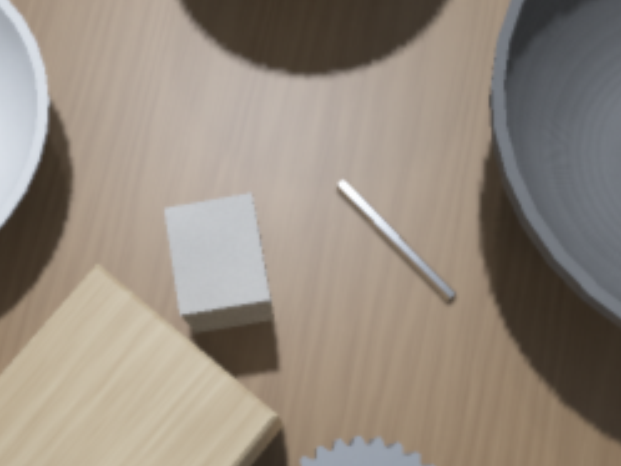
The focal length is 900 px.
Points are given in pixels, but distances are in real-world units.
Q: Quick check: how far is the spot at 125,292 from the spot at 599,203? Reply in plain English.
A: It's about 14.1 centimeters.
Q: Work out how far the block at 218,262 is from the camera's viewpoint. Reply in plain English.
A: 23.4 centimeters or so.
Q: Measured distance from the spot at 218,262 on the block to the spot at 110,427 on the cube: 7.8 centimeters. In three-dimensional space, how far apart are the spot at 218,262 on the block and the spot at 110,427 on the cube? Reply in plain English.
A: Based on your figure, 7.8 centimeters.
